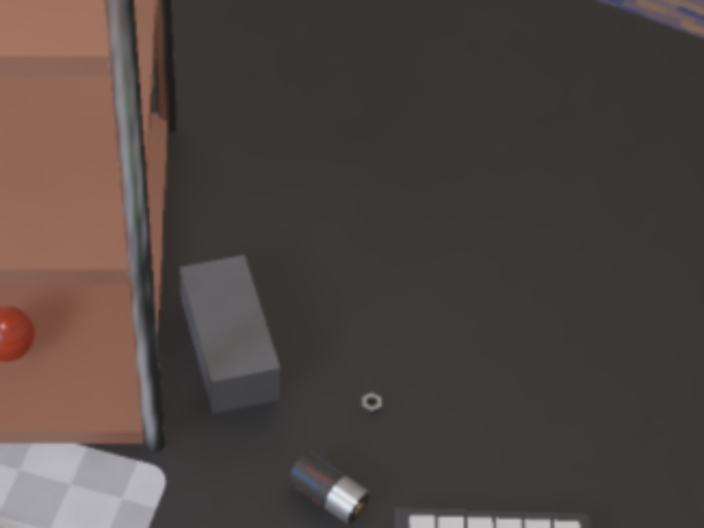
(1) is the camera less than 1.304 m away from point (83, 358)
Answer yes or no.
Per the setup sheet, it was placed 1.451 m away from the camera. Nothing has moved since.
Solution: no
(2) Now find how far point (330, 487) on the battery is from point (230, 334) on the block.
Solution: approx. 0.17 m
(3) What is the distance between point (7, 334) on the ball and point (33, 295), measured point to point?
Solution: approx. 0.091 m
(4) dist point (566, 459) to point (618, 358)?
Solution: approx. 0.125 m
